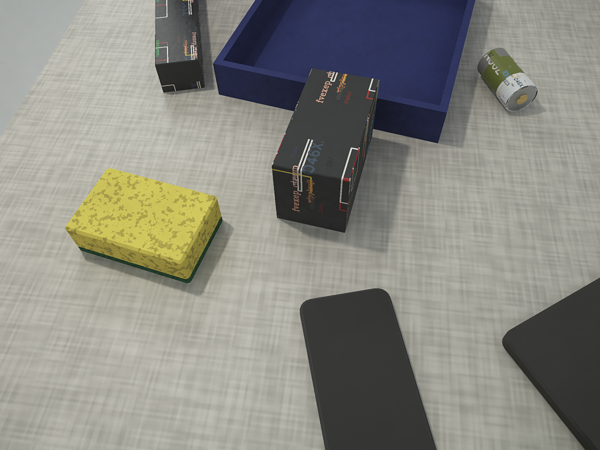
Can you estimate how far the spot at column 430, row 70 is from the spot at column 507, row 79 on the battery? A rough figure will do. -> Around 8 centimeters.
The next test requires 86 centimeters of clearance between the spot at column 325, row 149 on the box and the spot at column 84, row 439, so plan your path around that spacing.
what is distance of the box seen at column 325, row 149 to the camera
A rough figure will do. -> Roughly 40 centimeters.
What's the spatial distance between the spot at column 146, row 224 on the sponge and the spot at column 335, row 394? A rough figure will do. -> Around 20 centimeters, point to point.
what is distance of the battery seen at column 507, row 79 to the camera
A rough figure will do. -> About 50 centimeters from the camera.
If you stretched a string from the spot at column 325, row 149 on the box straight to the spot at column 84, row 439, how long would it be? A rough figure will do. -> My estimate is 27 centimeters.
